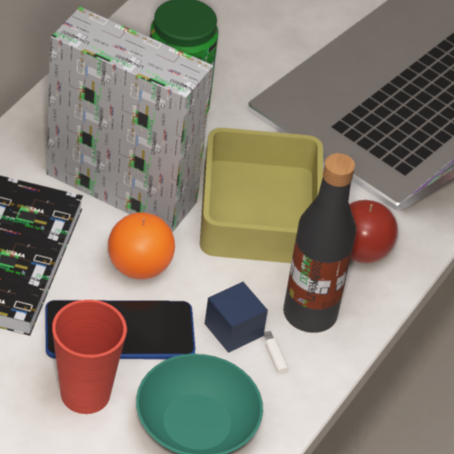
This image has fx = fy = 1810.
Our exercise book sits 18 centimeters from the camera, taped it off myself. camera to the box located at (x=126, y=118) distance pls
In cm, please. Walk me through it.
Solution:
Physical size ≈ 18.5 cm
Opposite edges: (48, 85), (202, 153)
Size in the image = √((202 − 48)² + (153 − 85)²) = 168 px
Depth = focal length × physical size ÷ size in the image = 1810 × 18.5 ÷ 168 = 199.3 cm
